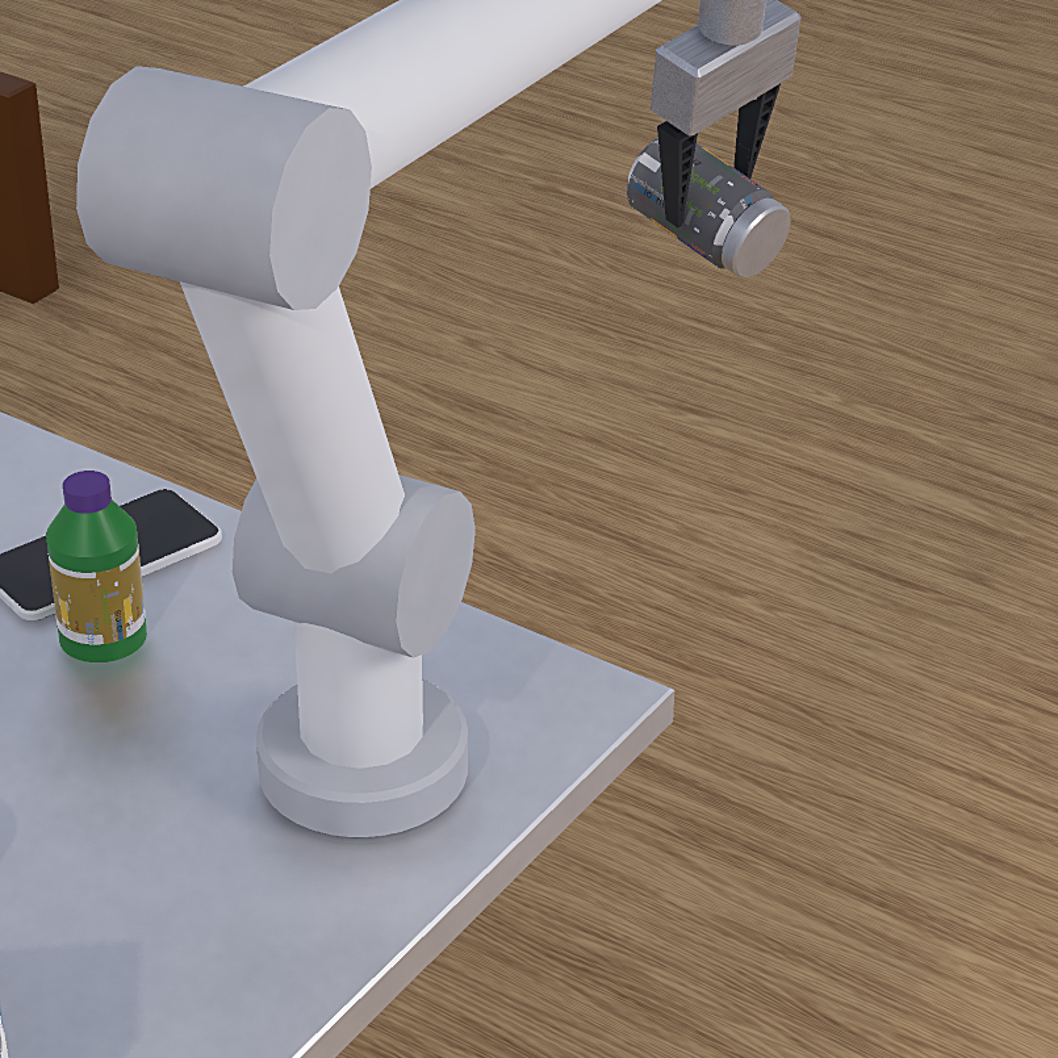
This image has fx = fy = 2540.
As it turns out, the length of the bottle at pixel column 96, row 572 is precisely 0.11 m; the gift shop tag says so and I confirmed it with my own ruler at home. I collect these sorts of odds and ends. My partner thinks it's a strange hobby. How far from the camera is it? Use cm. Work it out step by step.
Physical size ≈ 11.0 cm, as given
Endpoints: (84, 470), (106, 661)
Apparent size = √((106 − 84)² + (661 − 470)²) = 192 px
Depth = focal length × physical size / apparent size = 2540 × 11.0 / 192 = 145.5 cm
